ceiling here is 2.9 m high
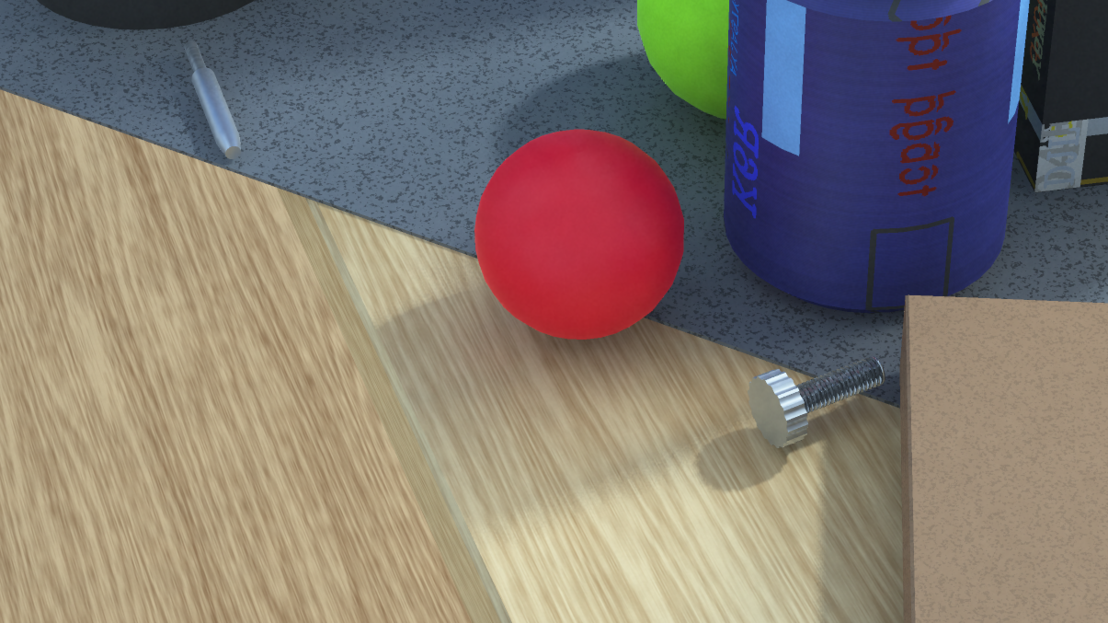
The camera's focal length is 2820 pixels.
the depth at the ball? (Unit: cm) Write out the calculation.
Physical size ≈ 5.4 cm
Endpoints: (474, 234), (683, 234)
Size in the image = 683 − 474 = 209 px
Distance from the camera = focal length × physical size / size in the image = 2820 × 5.4 / 209 = 72.9 cm
